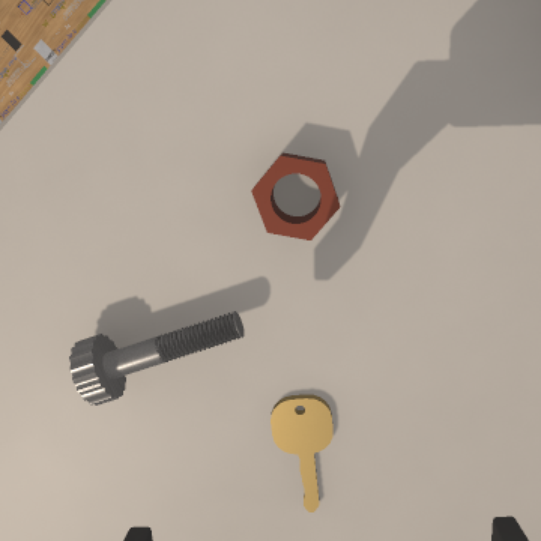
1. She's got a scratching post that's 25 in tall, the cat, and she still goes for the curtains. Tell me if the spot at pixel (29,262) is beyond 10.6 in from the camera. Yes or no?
No.
